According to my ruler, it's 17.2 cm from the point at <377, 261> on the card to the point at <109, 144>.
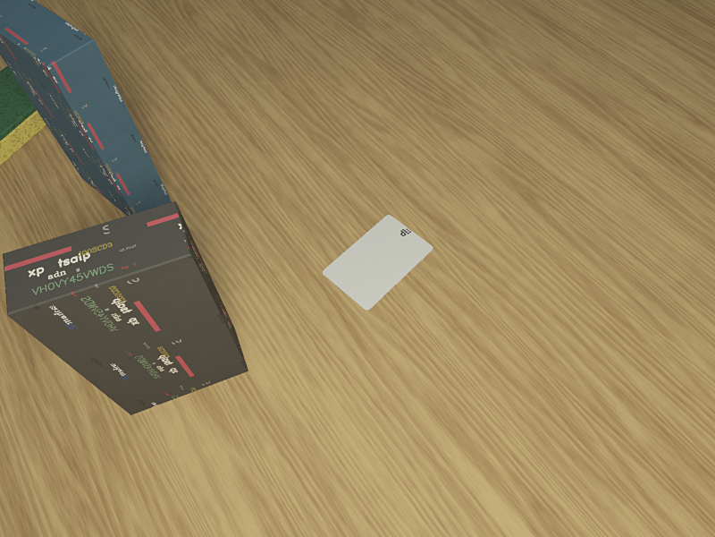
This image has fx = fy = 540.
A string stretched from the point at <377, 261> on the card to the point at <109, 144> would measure 17.2 cm.
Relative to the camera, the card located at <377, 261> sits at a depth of 34.9 cm.
